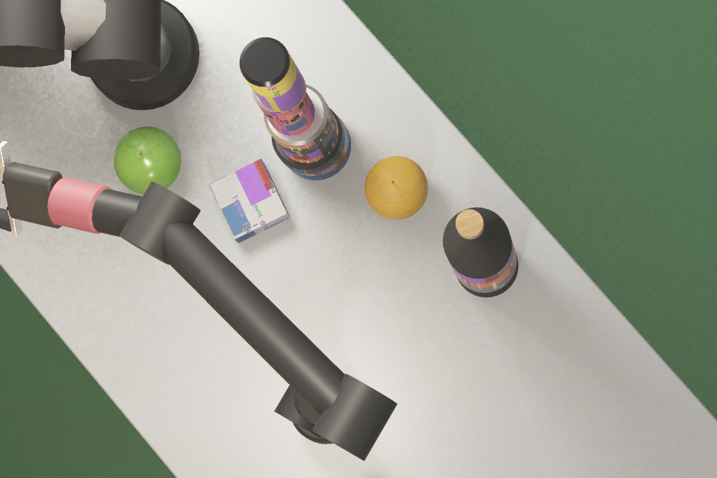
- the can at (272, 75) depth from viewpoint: 2.5m
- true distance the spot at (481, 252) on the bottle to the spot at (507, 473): 0.3m
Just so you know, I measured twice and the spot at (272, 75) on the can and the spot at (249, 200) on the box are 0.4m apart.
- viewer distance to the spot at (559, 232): 3.5m
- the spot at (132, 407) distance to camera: 2.7m
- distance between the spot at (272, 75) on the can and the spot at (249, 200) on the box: 0.4m
